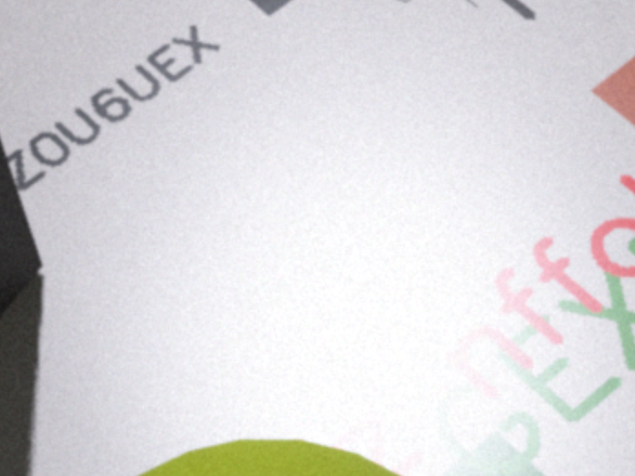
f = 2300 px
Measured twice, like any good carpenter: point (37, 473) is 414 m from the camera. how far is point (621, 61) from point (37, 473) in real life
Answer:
~141 millimetres.
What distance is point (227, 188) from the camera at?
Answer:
~446 millimetres.
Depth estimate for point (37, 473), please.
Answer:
414 m can't be right. It looks like about 414 millimetres.
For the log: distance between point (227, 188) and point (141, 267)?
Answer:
~24 millimetres.
